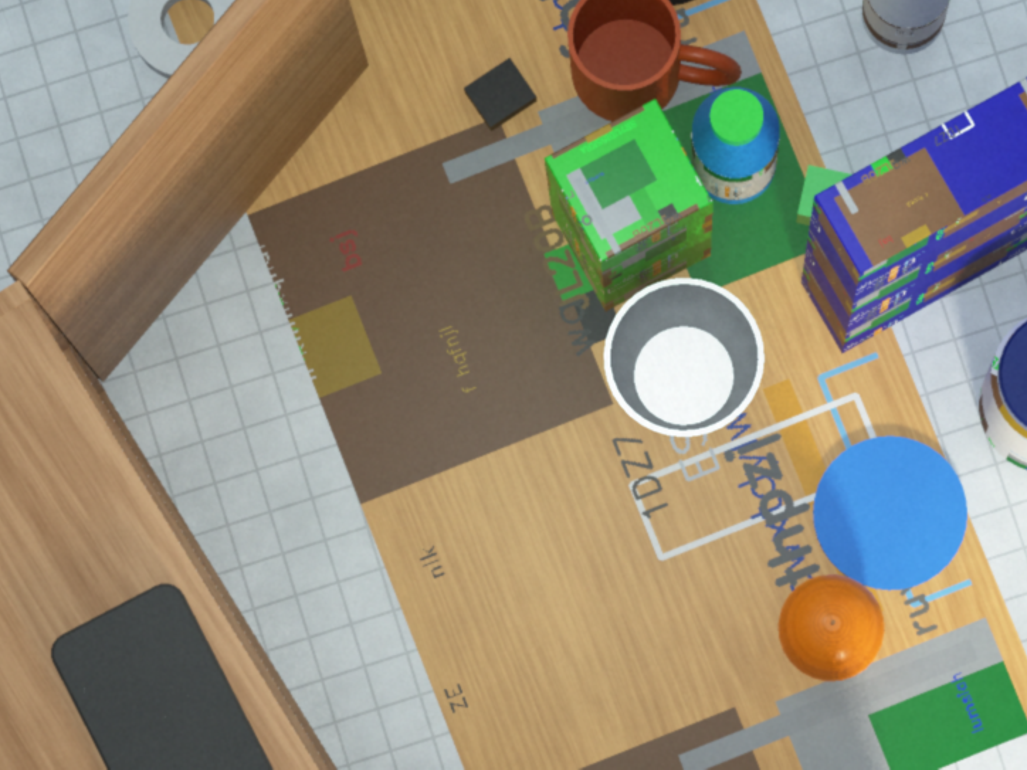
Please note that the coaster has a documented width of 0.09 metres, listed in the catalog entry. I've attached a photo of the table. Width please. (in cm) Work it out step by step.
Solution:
True size ≈ 9.0 cm (as stated)
There's nothing to calculate: the width is 9.0 cm.
